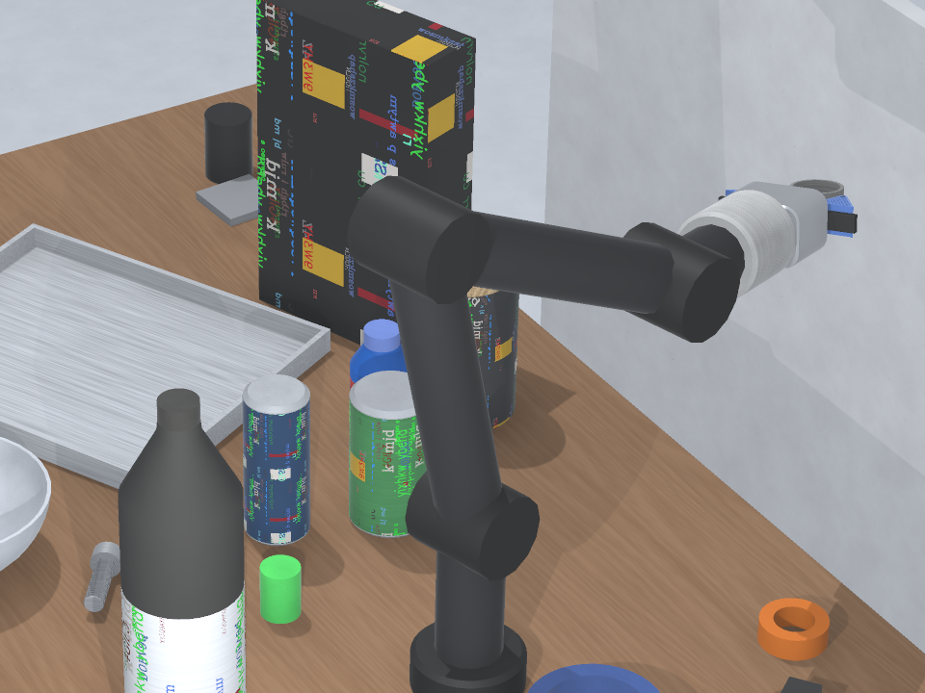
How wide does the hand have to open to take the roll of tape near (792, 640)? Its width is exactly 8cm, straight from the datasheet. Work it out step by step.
True size = 8.0 cm (from the question)
Answer: 8.0 cm
